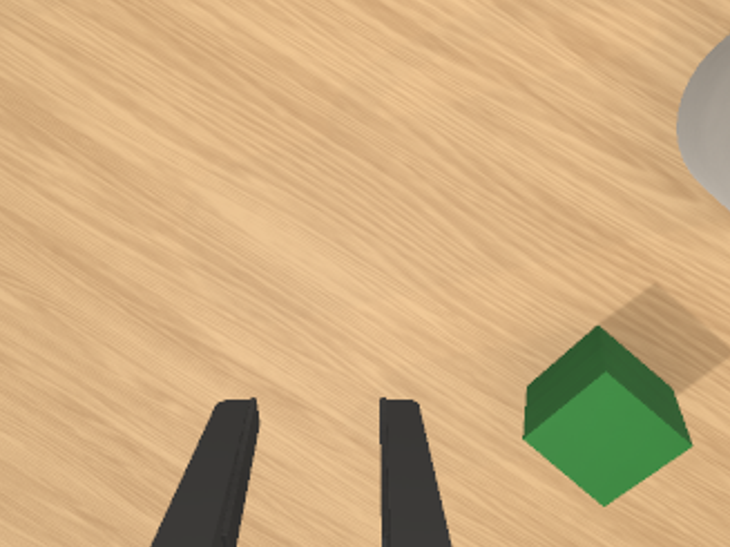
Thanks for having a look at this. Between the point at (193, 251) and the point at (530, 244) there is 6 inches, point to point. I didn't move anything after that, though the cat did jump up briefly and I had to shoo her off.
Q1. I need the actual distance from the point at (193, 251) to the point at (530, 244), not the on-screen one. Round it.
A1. 6 inches

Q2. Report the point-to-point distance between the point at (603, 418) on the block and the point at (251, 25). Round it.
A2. 8 inches

